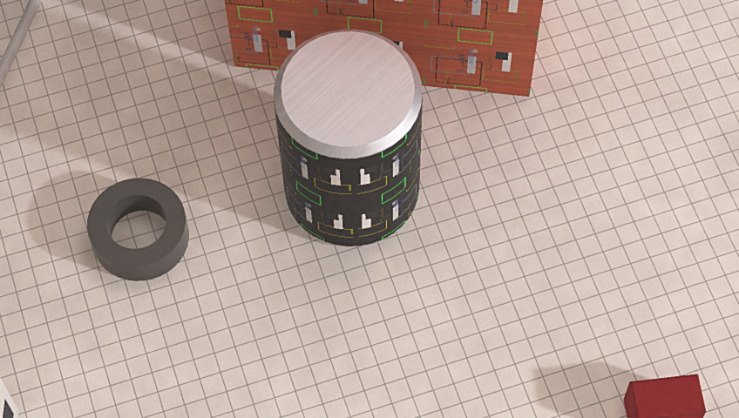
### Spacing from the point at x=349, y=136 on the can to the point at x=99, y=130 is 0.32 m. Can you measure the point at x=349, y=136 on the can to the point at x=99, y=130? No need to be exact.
0.32 m.

